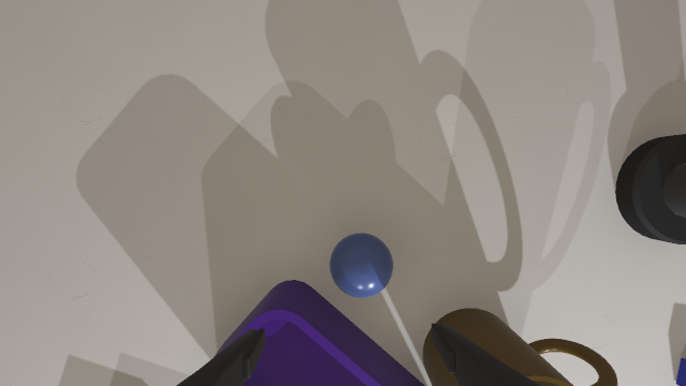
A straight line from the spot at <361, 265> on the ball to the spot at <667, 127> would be 11.3 inches long.
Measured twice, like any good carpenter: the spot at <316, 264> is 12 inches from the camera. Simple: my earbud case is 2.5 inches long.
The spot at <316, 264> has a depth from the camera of 12 inches.
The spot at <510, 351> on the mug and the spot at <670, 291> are 7.8 inches apart.
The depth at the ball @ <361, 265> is 10 inches.
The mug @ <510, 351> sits 9.1 inches from the camera.
